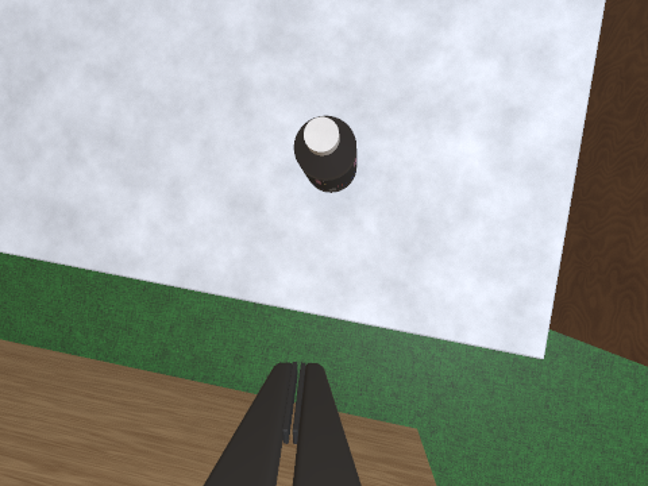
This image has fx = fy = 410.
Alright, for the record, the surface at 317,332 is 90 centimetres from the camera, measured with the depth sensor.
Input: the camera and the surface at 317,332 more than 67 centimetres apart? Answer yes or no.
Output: yes
